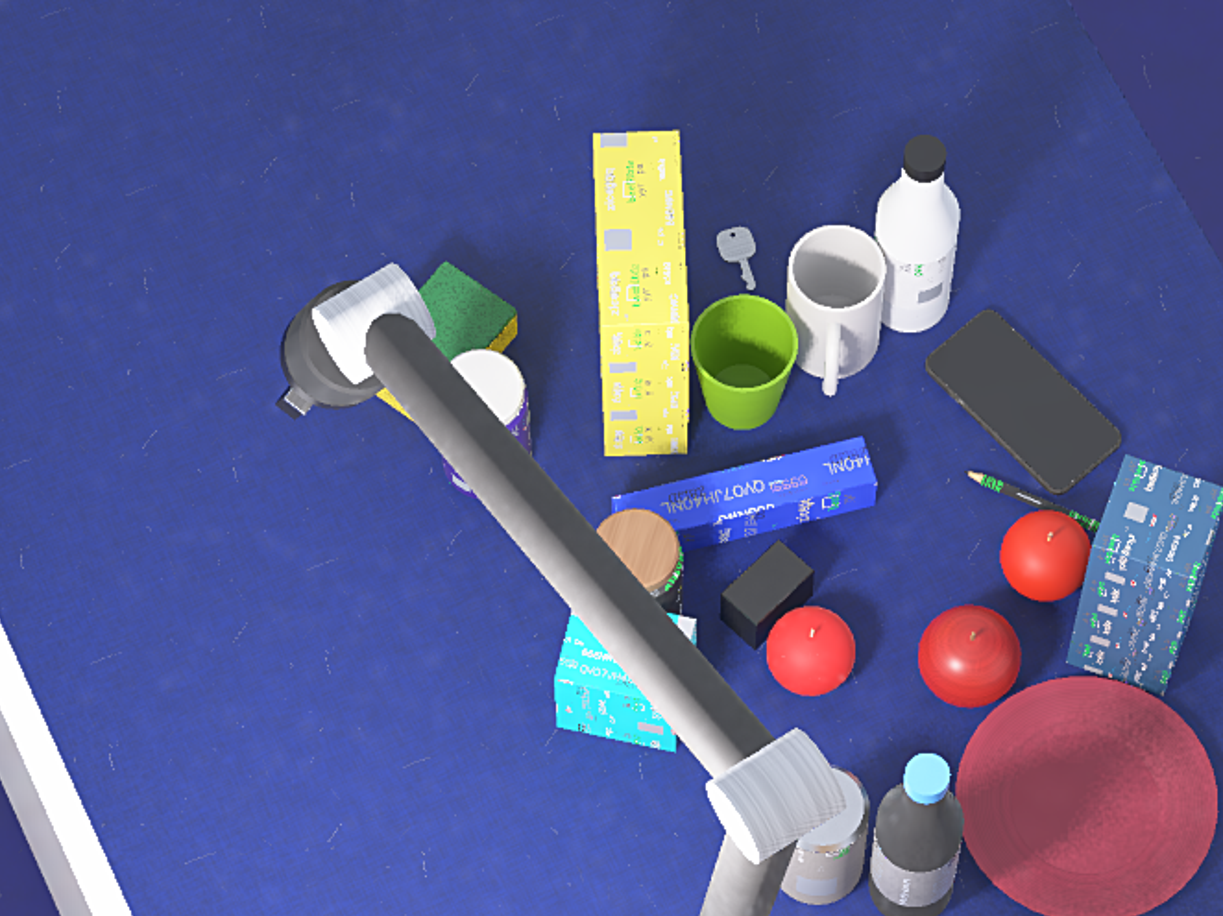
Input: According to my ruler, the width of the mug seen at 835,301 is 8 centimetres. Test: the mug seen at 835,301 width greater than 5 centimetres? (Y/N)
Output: Y
